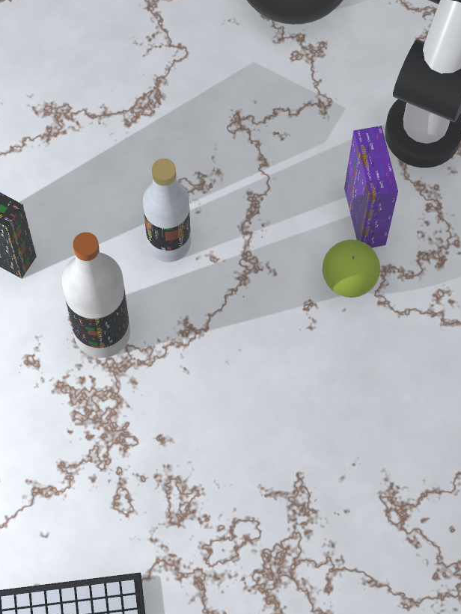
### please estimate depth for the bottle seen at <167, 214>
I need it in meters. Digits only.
2.19

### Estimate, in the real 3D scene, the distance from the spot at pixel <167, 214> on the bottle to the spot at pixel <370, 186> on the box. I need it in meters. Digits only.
0.26

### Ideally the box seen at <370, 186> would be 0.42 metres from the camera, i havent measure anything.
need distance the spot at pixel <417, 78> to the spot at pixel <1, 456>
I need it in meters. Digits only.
0.73

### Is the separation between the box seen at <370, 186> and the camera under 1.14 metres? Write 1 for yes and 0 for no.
0

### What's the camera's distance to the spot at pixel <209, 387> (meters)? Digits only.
2.27

